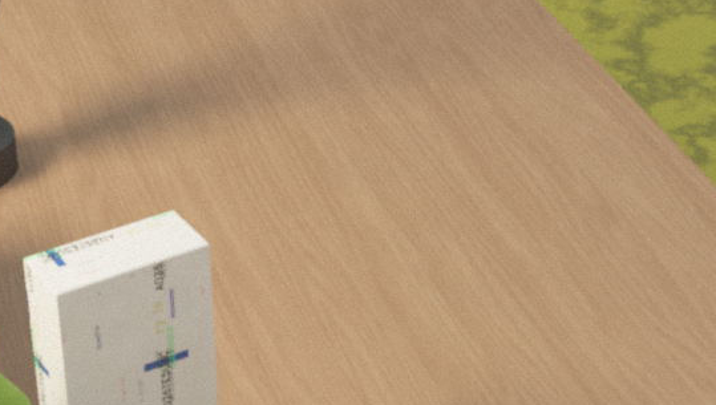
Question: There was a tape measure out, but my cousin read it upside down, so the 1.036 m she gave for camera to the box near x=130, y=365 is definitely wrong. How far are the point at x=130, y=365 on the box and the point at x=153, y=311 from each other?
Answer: approx 0.032 m

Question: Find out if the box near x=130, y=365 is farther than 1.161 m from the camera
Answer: no

